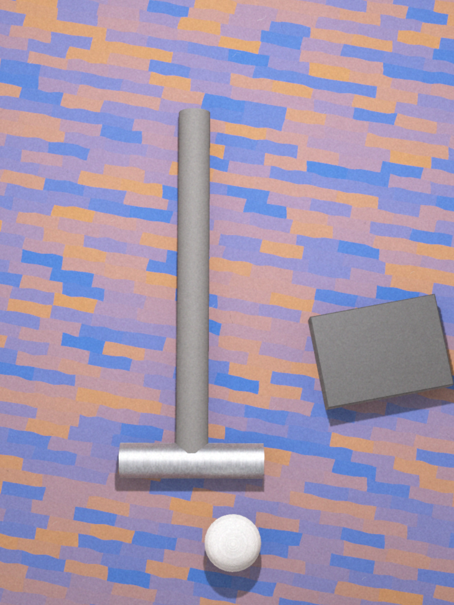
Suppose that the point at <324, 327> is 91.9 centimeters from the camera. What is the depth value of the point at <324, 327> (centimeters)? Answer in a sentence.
That's 91.9 centimeters.
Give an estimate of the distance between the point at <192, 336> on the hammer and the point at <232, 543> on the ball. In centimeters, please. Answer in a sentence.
I get 14.5 centimeters.
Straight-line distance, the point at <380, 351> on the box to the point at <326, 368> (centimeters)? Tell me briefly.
4 centimeters
